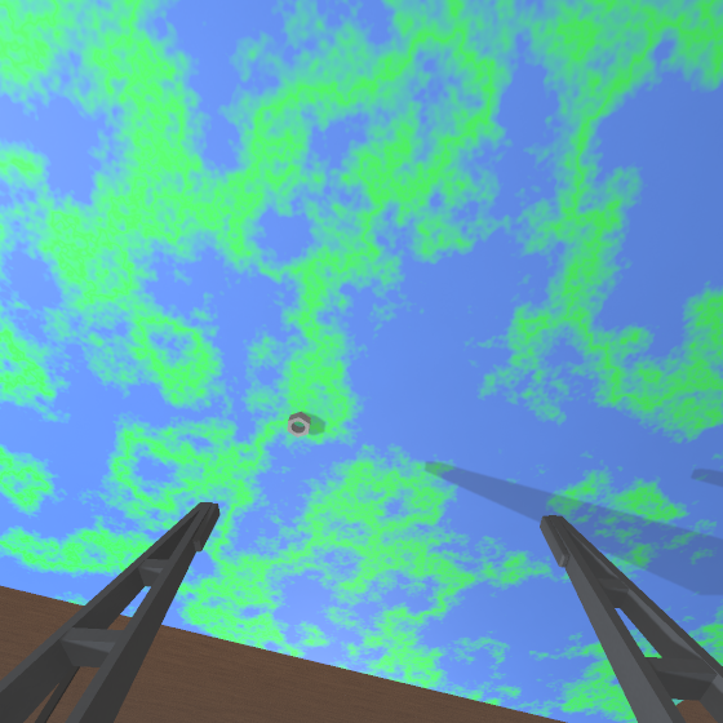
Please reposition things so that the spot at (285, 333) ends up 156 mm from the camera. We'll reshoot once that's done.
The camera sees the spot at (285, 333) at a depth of 151 mm.
